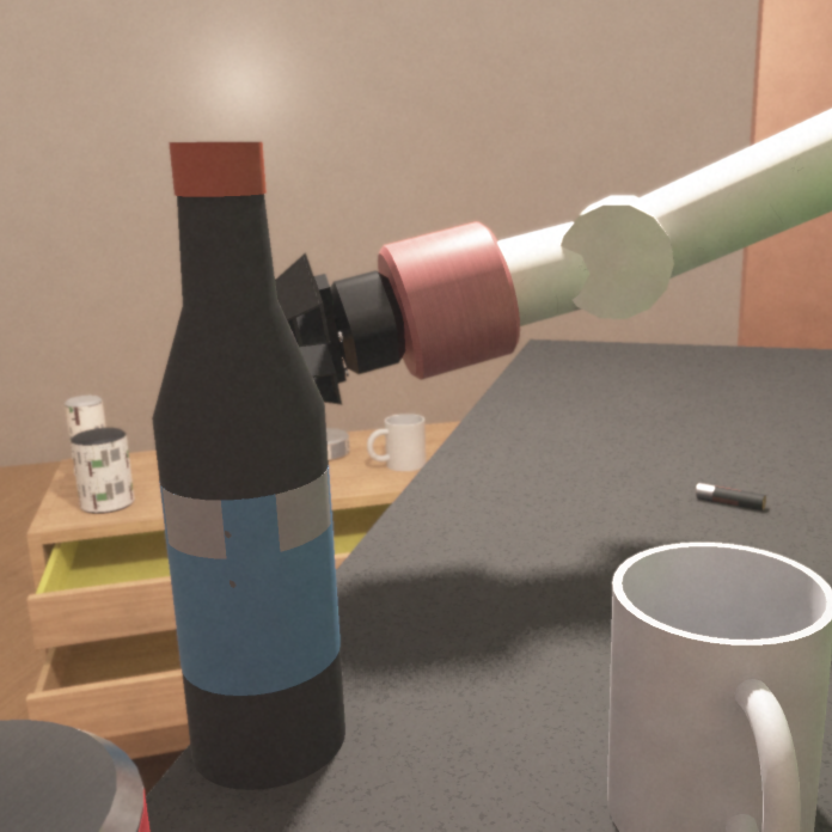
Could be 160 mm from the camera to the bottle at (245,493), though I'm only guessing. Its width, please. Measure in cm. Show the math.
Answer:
Depth ~ 32.4 cm
Endpoints: (158, 470), (328, 456)
Size in pixels = sqrt((328 - 158)**2 + (470 - 456)**2) = 171 px
Focal length ~ 920 px
Real size = depth * size in pixels / focal length = 32.4 * 171 / 920 = 6.0 cm
